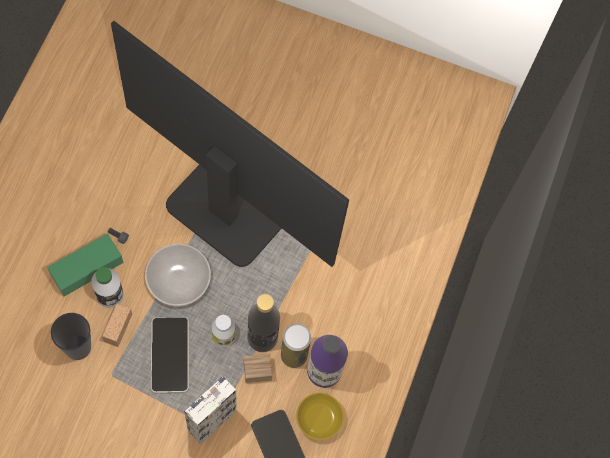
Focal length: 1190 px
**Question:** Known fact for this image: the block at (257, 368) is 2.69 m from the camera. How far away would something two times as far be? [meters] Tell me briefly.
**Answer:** That comes to 5.38 m.

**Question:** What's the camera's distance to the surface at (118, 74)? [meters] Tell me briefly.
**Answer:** In camera coordinates, the surface at (118, 74) has a depth of 2.99 m.

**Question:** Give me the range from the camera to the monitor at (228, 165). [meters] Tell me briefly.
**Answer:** Seen from the camera, the monitor at (228, 165) lies at a depth of 2.56 m.

